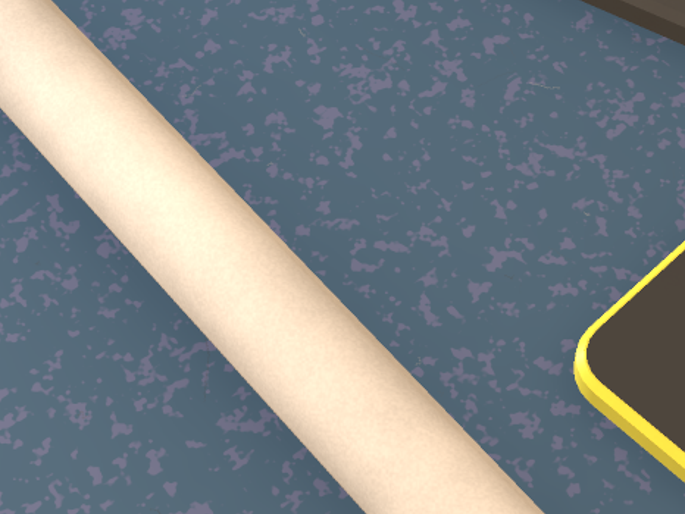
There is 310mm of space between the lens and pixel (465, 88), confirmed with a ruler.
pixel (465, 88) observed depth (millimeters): 310
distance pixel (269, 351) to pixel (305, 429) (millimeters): 12
